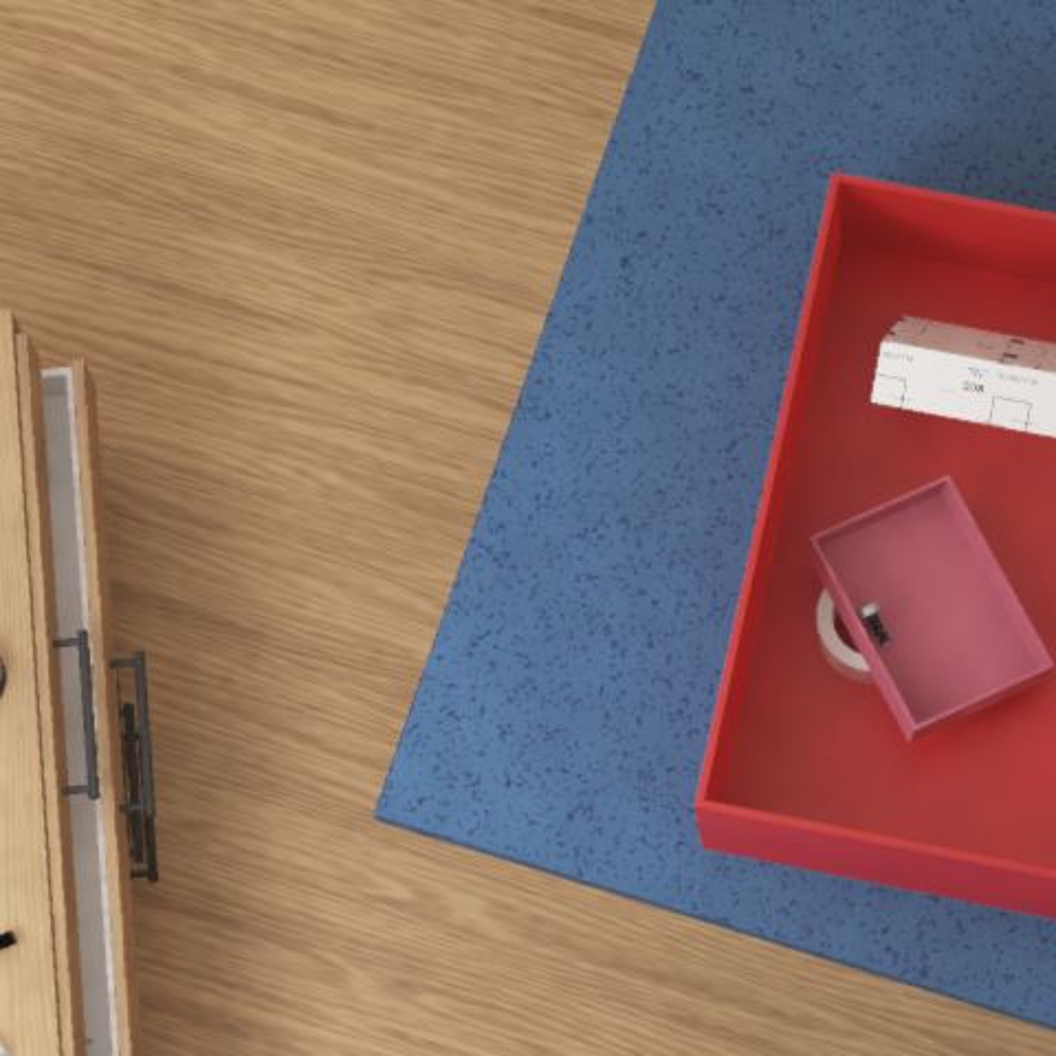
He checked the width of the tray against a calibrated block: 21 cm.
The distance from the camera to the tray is 593 cm.
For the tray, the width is 21 cm.
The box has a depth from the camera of 579 cm.
